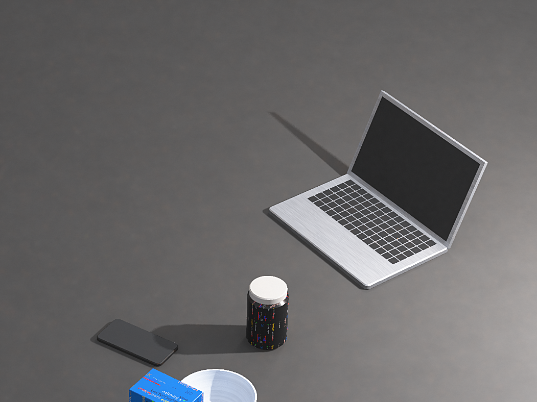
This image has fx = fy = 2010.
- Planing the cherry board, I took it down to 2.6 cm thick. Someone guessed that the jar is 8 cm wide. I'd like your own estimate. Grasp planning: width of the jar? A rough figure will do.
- 7 cm.
